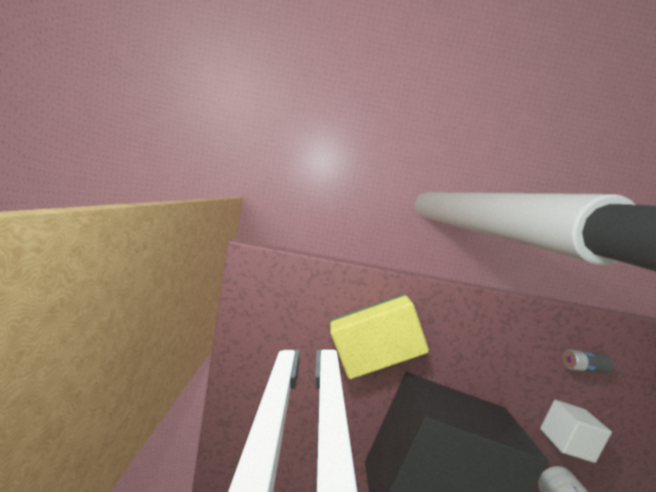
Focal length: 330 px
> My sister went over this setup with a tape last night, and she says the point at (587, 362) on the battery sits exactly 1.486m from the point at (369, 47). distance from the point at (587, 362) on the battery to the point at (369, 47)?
The 3D distance between the point at (587, 362) on the battery and the point at (369, 47) comes to 1.486m.
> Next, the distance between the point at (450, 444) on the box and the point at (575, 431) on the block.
The direct distance between the point at (450, 444) on the box and the point at (575, 431) on the block works out to 0.266m.
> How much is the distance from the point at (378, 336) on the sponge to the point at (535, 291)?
A straight line from the point at (378, 336) on the sponge to the point at (535, 291) would be 1.508m long.
